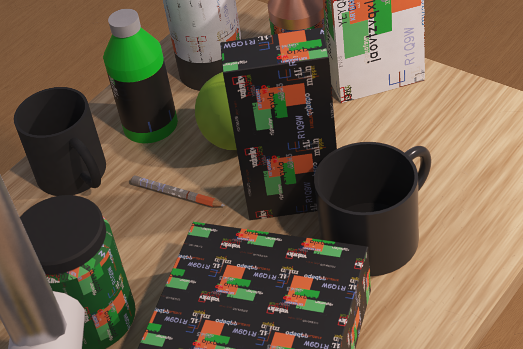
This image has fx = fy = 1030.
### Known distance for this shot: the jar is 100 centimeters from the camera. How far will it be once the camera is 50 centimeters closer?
50 centimeters

